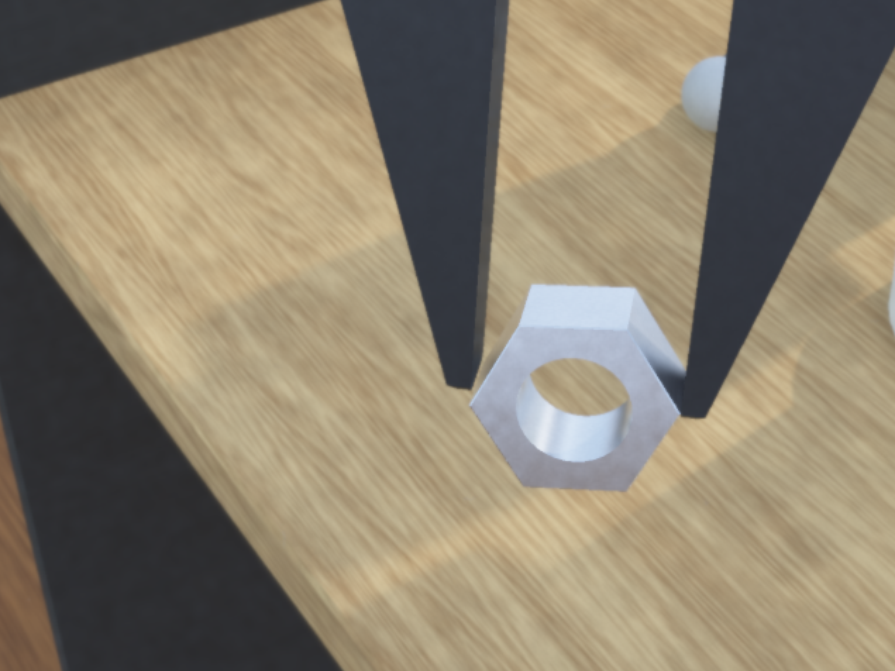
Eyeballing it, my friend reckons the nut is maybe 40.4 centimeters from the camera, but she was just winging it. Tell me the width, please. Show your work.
Depth ≈ 32.8 cm
Edge pixels: (476, 382), (682, 392)
Apparent span = sqrt((682 - 476)^2 + (392 - 382)^2) = 206 px
Focal length ≈ 1890 px
True span = depth * apparent span / focal length = 32.8 * 206 / 1890 = 3.6 cm
